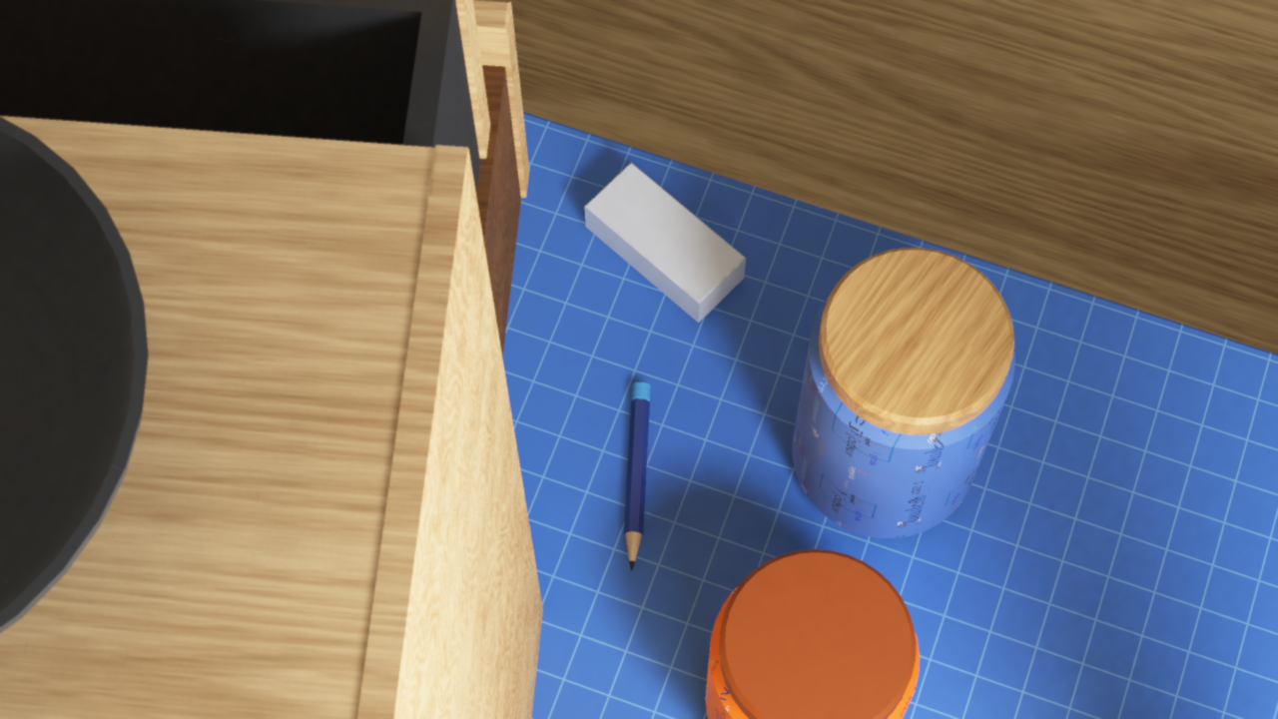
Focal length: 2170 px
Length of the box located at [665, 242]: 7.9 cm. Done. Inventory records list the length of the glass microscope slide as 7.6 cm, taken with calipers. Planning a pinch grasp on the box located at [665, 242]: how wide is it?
3.8 cm

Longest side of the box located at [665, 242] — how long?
7.9 cm.

